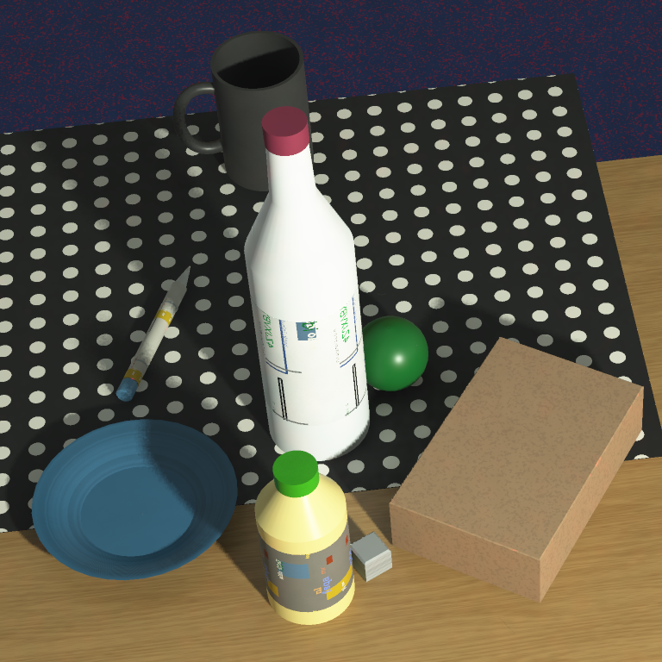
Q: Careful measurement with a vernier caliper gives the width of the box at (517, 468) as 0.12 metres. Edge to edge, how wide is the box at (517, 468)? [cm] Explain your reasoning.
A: Actual size ≈ 12.0 cm (as stated)
Answer: 12.0 cm
